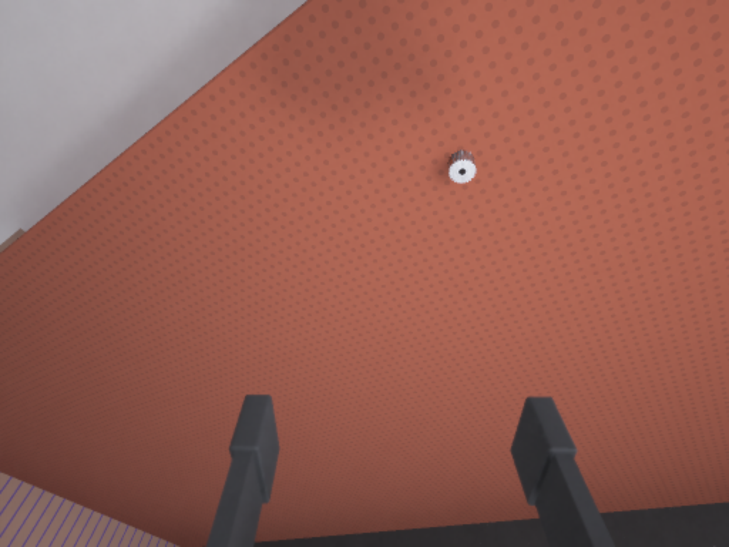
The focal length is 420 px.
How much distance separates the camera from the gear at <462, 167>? Depth: 38.7 centimeters.
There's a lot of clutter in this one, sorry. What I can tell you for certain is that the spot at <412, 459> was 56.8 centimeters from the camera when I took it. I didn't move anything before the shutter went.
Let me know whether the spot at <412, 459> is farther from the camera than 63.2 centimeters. no
